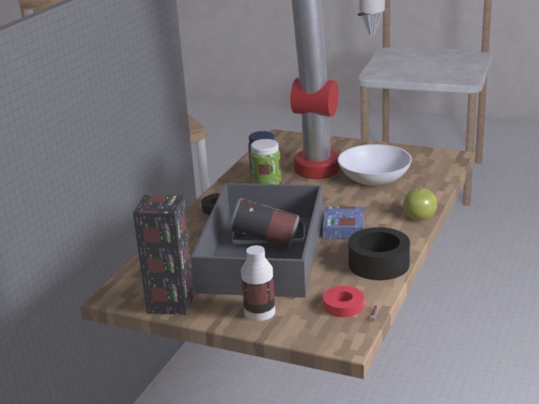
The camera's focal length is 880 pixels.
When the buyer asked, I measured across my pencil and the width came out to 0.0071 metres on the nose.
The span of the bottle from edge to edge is 0.05 metres.
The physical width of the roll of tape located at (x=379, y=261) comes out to 0.11 metres.
